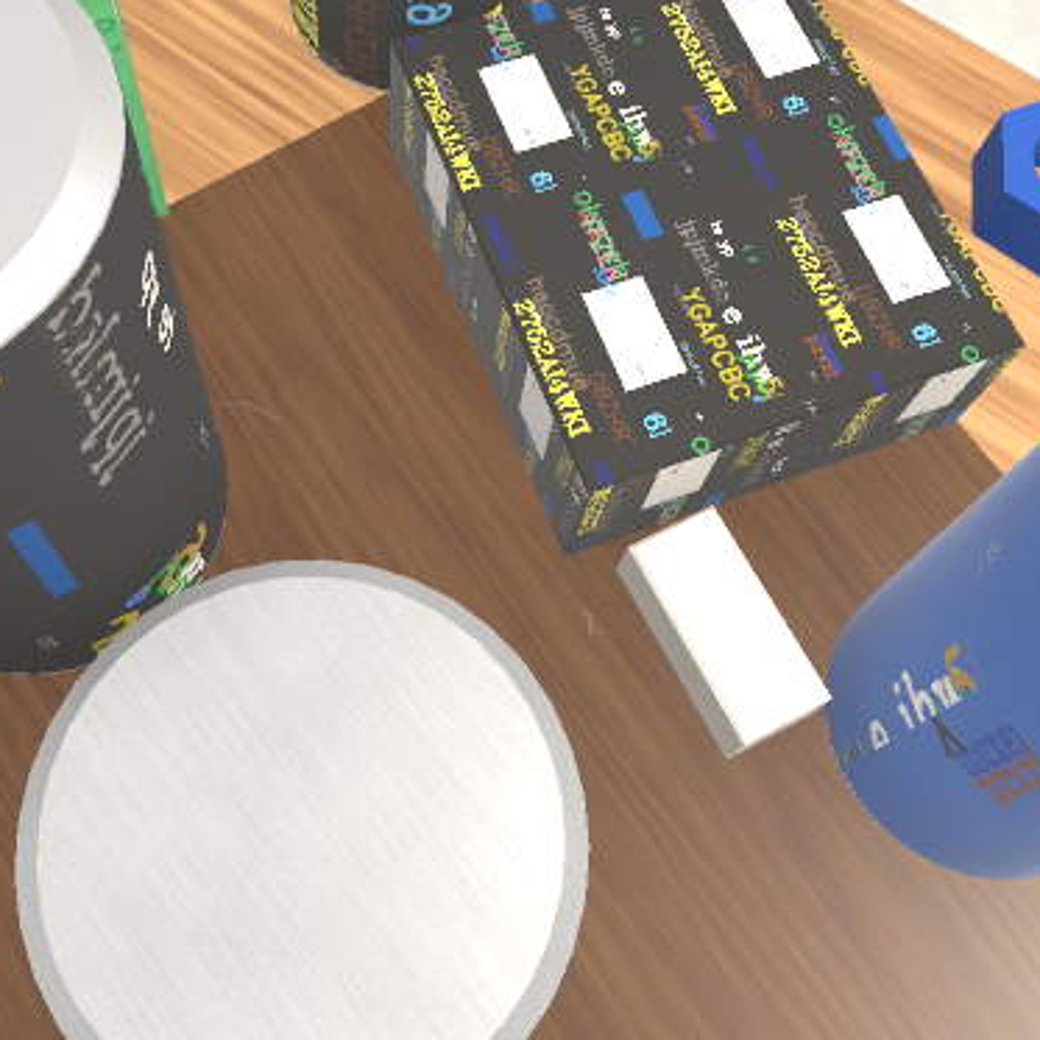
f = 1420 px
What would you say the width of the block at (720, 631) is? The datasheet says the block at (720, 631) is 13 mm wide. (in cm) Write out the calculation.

Physical size = 1.3 cm (from the question)
No estimate is needed, so the answer is 1.3 cm.
